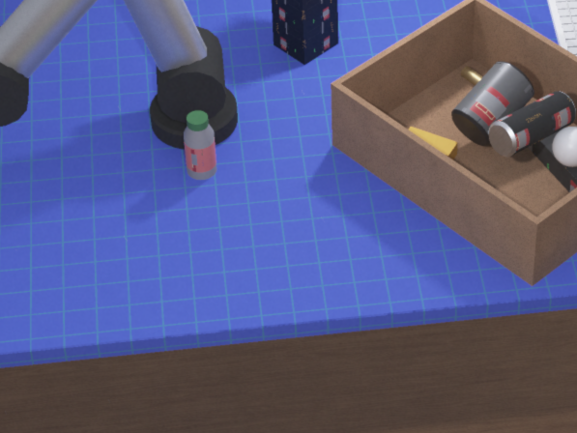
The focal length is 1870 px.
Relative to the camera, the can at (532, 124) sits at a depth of 2.61 m.
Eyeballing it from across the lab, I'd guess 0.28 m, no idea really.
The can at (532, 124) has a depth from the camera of 2.61 m.
